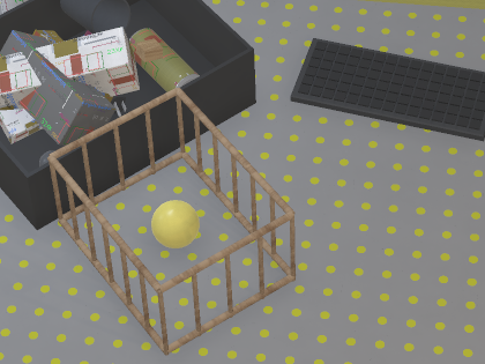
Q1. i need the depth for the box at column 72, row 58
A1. 8.6 feet

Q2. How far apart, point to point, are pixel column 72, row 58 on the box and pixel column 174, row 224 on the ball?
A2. 1 foot

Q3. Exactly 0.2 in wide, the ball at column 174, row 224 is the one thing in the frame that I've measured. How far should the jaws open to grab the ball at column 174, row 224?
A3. That 0.2 in doesn't fit this picture. I'd estimate 0.2 feet.

